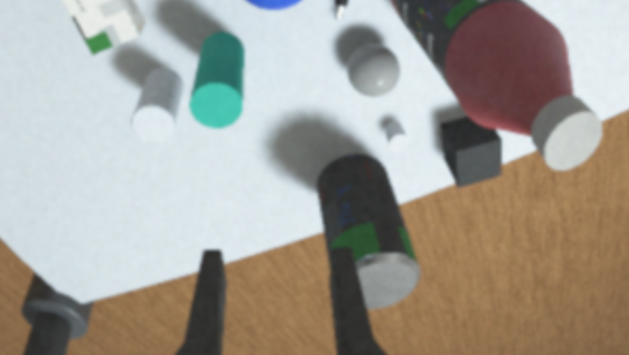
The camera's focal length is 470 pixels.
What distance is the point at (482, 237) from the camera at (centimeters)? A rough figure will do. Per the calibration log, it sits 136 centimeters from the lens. 136 centimeters
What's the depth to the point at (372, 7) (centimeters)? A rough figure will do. 24 centimeters
